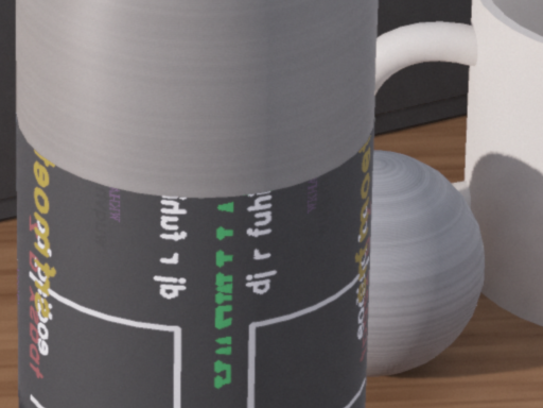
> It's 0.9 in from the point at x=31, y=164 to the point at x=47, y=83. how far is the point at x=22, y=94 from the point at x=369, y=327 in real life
8 in
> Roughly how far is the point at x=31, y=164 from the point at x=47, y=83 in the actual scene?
0.9 in
